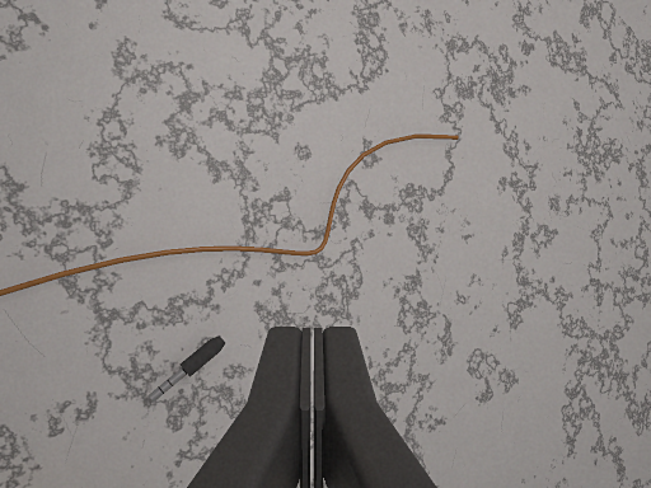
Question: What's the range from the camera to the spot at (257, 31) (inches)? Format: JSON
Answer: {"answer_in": 16.3}

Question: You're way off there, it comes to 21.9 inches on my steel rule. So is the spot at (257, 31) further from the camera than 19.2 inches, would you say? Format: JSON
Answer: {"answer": true}

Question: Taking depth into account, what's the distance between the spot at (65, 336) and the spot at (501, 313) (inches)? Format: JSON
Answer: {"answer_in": 20.6}

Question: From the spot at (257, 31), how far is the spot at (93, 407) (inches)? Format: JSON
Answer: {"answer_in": 16.3}

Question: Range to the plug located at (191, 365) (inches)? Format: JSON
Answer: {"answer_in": 19.6}

